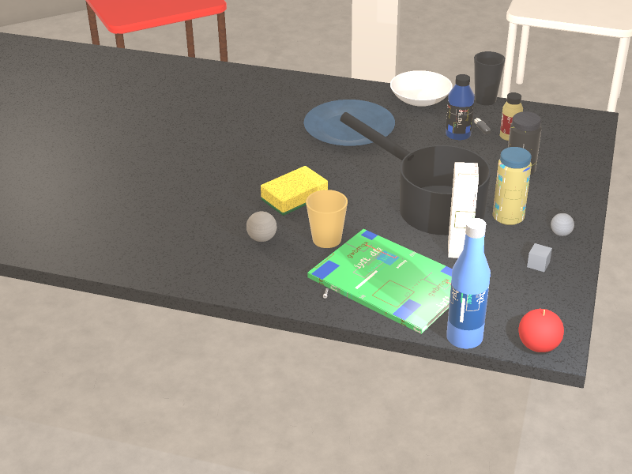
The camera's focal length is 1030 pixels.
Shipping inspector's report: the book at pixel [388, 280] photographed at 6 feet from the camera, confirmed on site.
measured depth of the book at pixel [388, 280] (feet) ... 6
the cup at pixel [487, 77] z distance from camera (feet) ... 7.5
